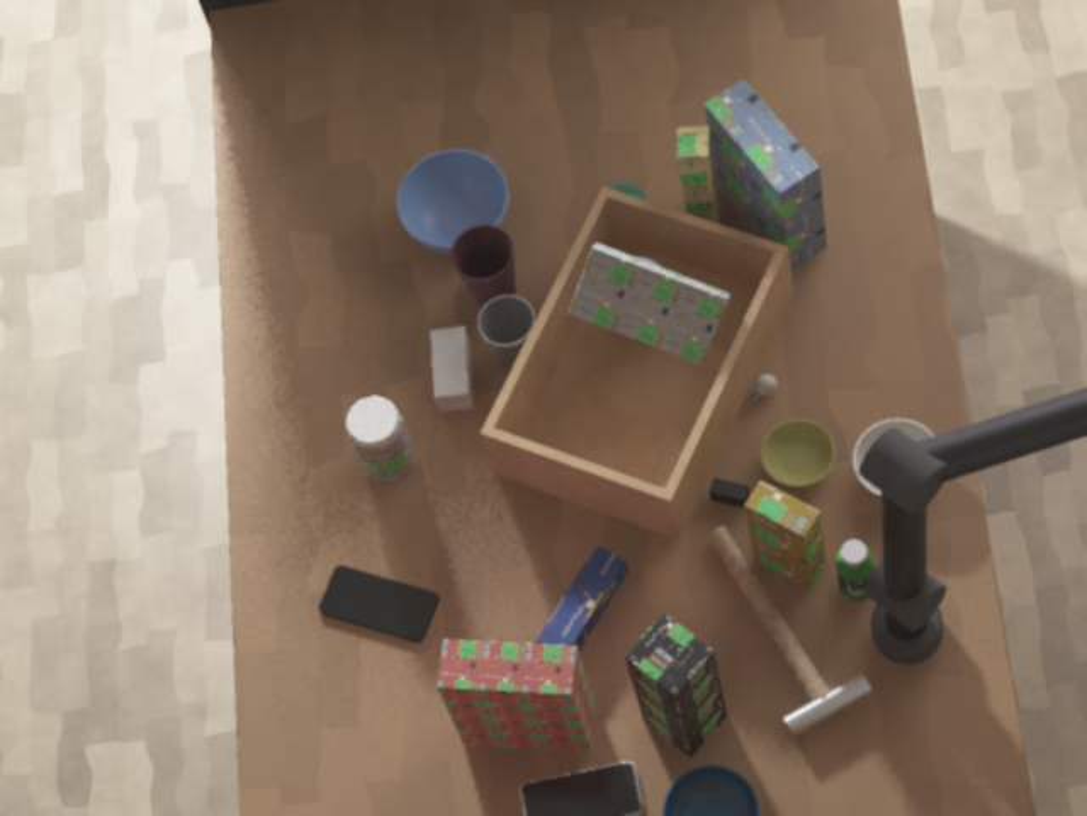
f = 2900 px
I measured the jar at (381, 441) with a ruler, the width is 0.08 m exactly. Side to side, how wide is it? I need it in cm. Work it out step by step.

Real size = 8.0 cm, as given
No estimate is needed, so the answer is 8.0 cm.
